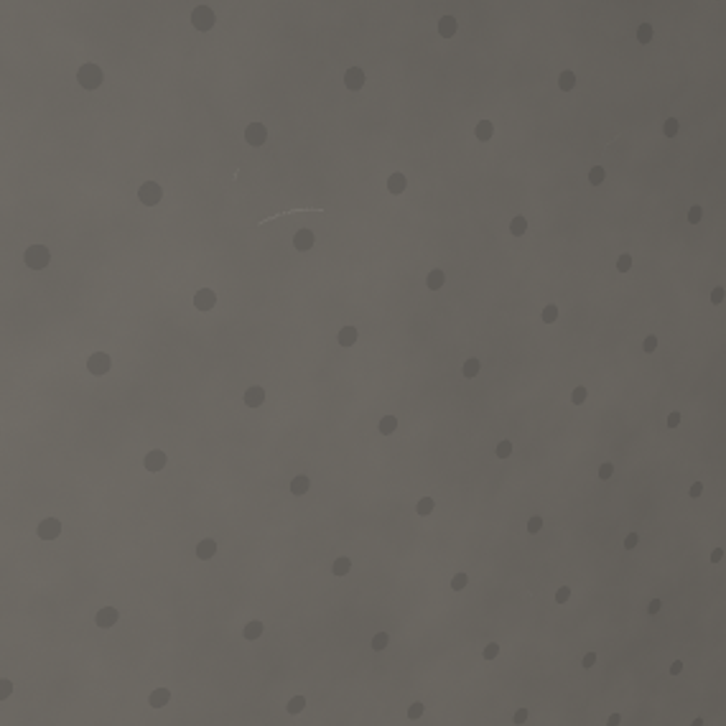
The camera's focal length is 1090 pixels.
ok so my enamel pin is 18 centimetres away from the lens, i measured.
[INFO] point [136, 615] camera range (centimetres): 44.3
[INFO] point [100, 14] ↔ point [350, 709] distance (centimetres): 32.3
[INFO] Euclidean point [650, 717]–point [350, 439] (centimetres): 27.1
